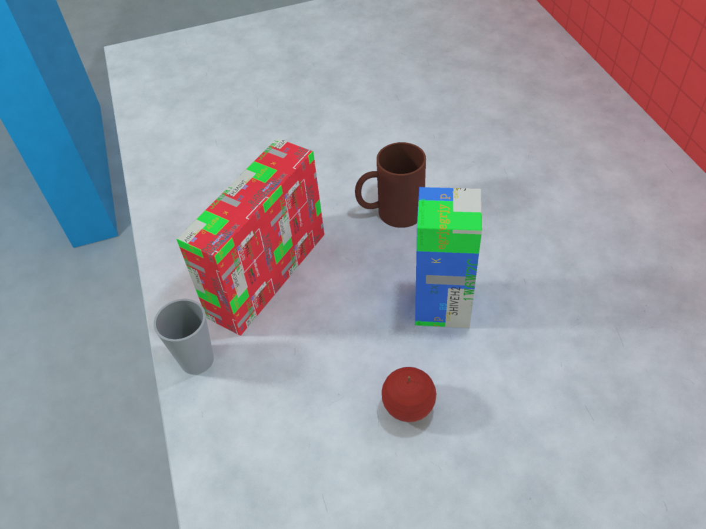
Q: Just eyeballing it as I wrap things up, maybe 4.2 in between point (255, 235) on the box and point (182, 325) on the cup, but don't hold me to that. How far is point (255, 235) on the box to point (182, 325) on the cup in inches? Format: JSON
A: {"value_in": 6.2}
